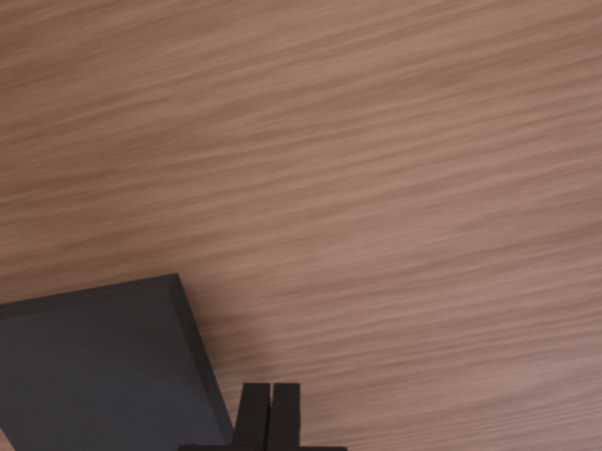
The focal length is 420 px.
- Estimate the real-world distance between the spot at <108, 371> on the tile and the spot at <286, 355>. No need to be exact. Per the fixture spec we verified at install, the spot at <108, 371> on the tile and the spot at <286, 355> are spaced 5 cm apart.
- 5 cm
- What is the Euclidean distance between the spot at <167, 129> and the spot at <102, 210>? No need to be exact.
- 3 cm
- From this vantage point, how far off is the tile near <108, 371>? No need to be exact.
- 12 cm
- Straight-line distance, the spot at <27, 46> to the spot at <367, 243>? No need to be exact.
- 9 cm
